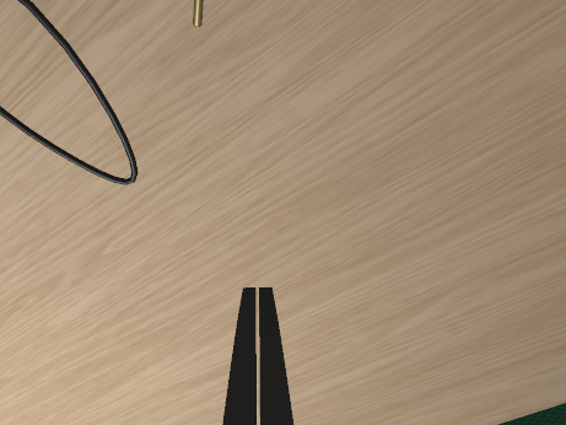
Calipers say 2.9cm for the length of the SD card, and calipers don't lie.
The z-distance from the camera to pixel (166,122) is 26cm.
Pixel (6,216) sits 29cm from the camera.
